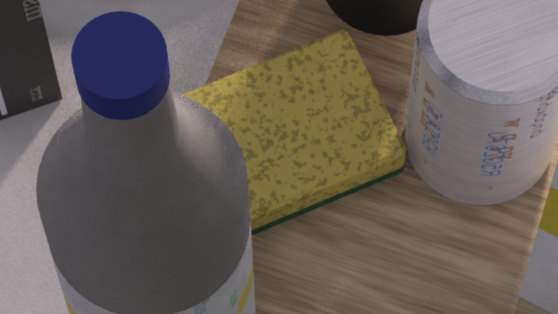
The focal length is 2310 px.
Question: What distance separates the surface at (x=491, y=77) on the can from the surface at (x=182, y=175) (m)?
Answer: About 0.176 meters.

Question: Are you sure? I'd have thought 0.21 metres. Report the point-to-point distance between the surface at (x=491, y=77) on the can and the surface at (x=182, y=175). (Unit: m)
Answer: About 0.176 meters.

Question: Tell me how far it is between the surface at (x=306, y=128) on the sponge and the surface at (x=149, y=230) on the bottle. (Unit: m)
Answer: About 0.227 meters.

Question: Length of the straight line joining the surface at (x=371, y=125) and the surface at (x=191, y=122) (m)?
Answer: About 0.228 meters.

